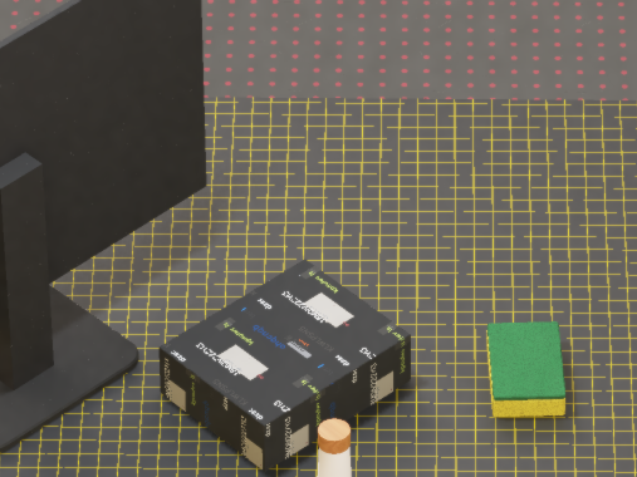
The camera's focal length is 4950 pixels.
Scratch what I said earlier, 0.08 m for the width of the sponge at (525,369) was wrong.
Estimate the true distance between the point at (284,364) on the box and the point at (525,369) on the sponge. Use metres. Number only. 0.25
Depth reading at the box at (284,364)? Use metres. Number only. 5.01
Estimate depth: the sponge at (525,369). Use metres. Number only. 5.05
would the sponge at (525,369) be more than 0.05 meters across yes
